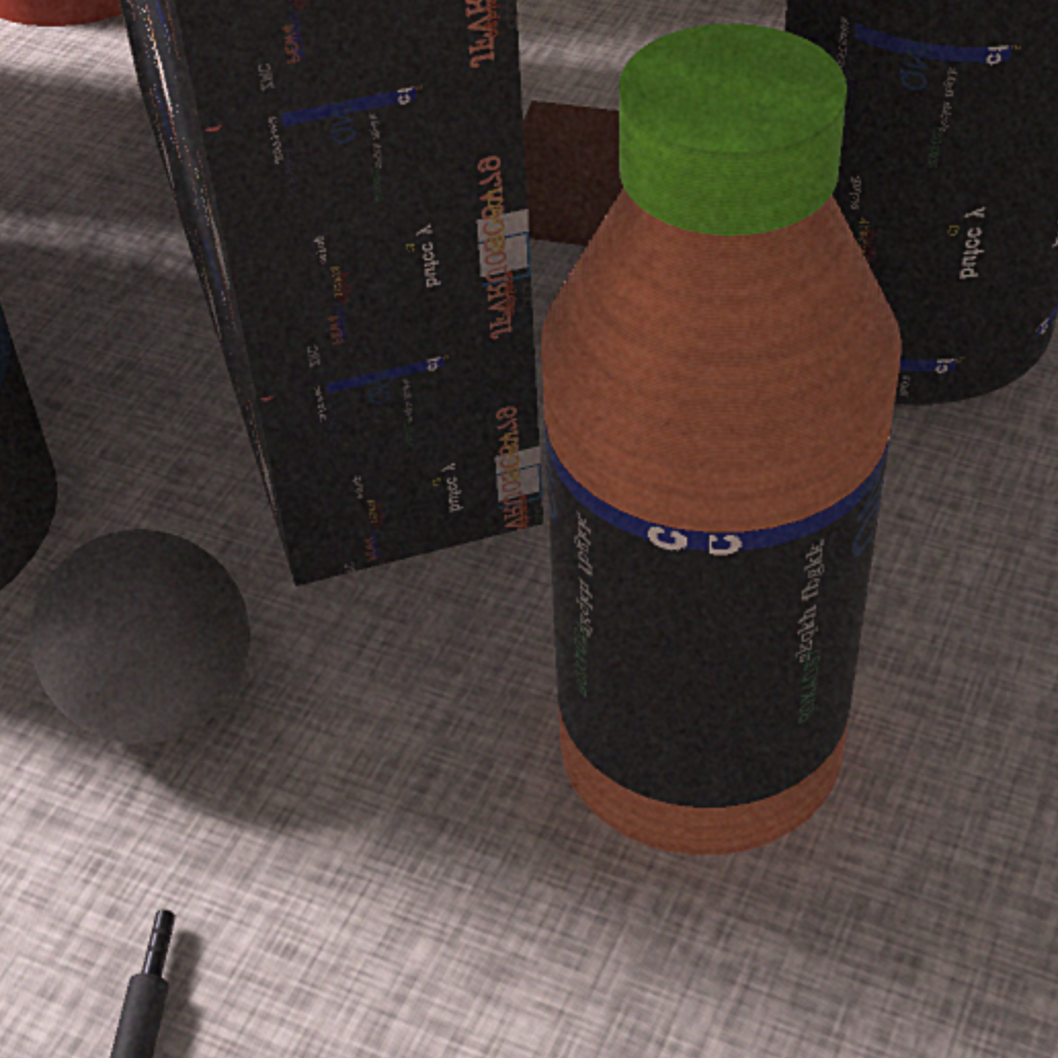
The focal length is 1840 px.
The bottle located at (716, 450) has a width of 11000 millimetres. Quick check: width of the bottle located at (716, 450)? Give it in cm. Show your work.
11000 millimetres can't be right, so I'll go by the picture.
Distance ≈ 27.3 cm
Edge pixels: (546, 438), (888, 438)
Size in the image = 888 - 546 = 342 px
Real size = distance * size in the image / focal length = 27.3 * 342 / 1840 = 5.1 cm
